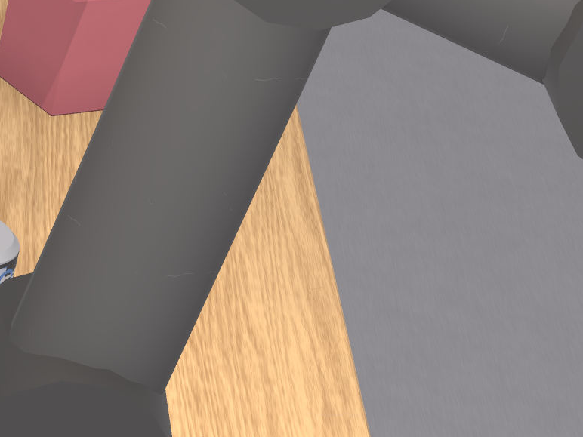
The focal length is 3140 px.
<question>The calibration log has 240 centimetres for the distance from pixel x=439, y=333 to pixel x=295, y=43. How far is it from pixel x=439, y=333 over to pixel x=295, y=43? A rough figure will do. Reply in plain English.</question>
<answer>240 centimetres</answer>
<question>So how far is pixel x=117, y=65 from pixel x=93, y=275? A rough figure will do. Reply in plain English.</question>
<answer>It comes to 69 centimetres.</answer>
